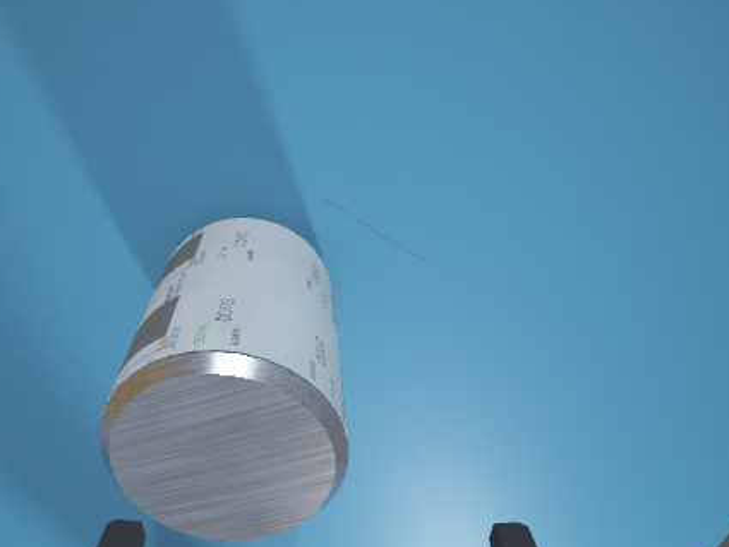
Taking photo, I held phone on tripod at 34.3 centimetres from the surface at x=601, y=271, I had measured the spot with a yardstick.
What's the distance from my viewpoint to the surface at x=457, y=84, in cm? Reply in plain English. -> 29 centimetres from the camera.
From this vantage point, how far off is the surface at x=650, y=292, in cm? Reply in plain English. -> The camera is 35.3 centimetres from the surface at x=650, y=292.
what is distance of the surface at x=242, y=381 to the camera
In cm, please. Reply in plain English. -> The depth is 18.8 centimetres.
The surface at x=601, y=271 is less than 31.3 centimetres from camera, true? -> no
